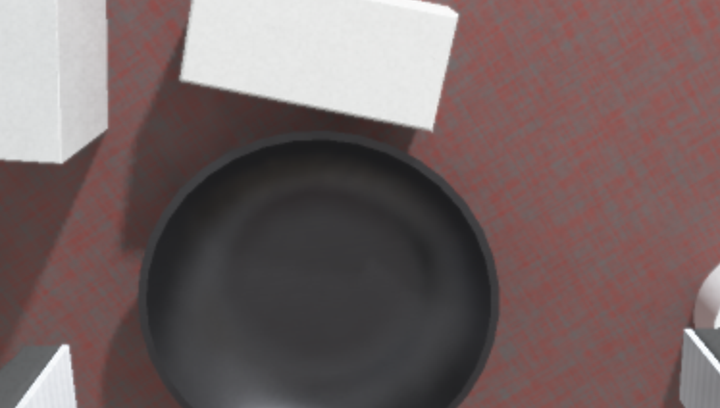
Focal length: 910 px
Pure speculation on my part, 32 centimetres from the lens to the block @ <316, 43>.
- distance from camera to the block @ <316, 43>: 28.7 centimetres.
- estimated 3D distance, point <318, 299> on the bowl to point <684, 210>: 14.2 centimetres.
